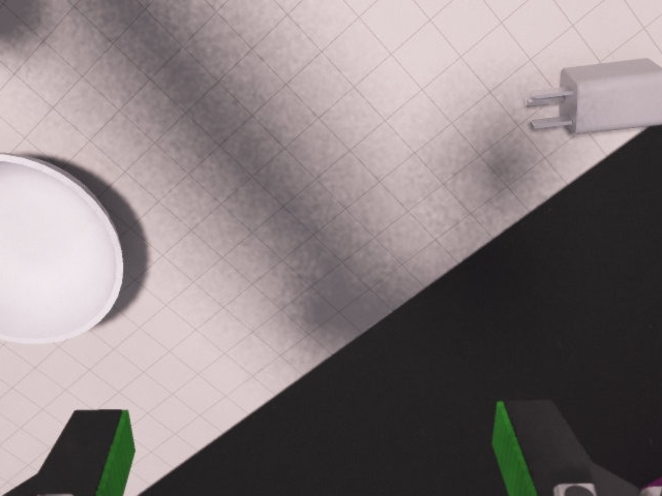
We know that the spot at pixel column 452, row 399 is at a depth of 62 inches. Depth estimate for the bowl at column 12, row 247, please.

It's 15 inches away.

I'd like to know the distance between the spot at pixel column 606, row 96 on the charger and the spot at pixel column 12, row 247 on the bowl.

It comes to 12 inches.

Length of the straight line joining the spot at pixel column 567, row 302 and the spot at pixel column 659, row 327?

Straight line: 8 inches.

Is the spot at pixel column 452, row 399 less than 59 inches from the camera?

No

